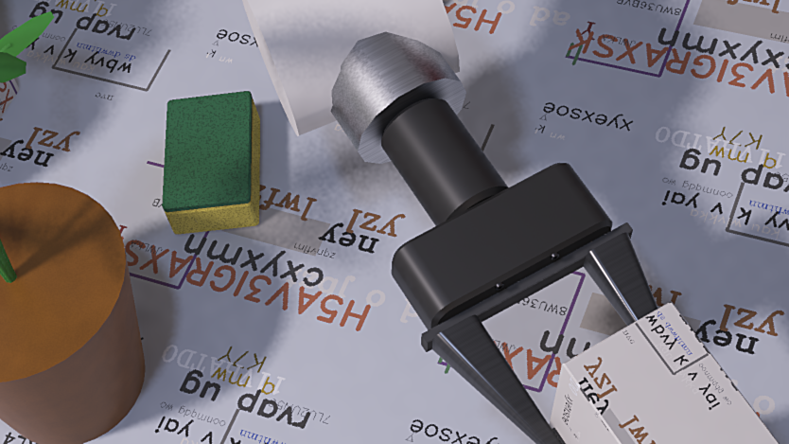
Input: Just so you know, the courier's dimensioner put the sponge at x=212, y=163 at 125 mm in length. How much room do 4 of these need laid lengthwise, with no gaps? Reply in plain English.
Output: Going by the figure you gave, it's 500 mm.
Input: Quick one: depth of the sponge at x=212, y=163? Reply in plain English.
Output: The distance between the lens and the sponge at x=212, y=163 is 1533 mm.
